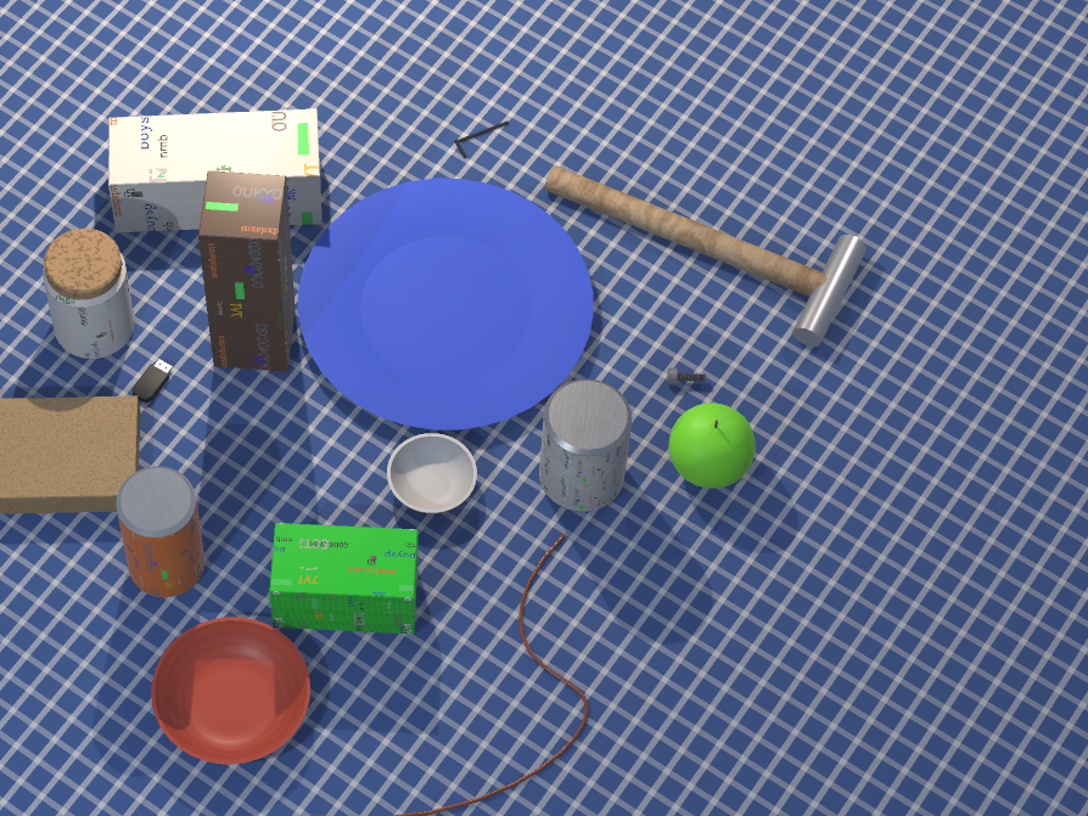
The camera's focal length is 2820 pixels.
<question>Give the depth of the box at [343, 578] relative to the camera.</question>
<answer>approx. 234 centimeters</answer>
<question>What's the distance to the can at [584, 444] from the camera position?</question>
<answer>approx. 235 centimeters</answer>
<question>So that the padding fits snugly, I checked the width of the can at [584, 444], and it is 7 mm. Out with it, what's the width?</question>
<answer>About 7 centimeters, going by the photo. Is 7 mm a typo?</answer>
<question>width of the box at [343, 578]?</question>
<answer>approx. 12 centimeters</answer>
